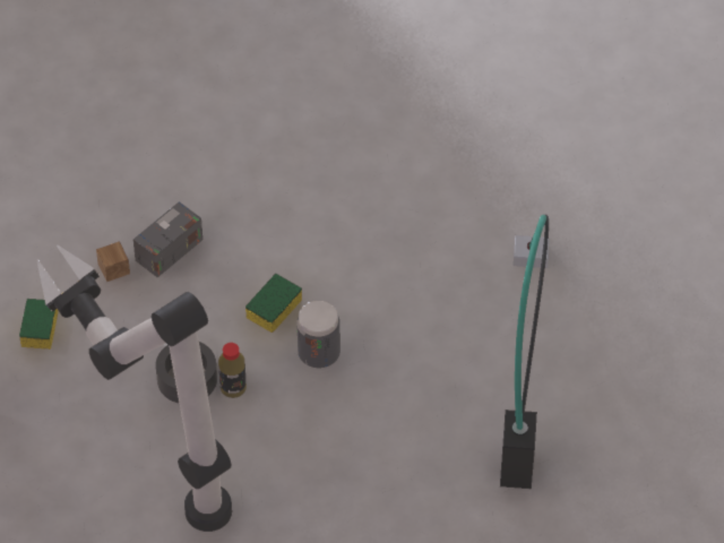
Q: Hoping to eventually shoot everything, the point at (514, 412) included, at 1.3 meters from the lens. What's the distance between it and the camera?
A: 4.94 meters
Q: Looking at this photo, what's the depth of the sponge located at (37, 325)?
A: 5.17 meters
